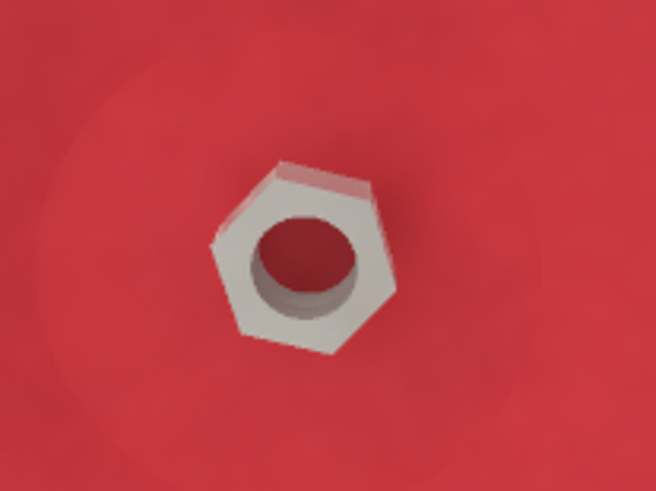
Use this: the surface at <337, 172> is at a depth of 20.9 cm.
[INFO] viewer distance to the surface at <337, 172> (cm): 20.9
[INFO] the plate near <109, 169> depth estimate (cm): 21
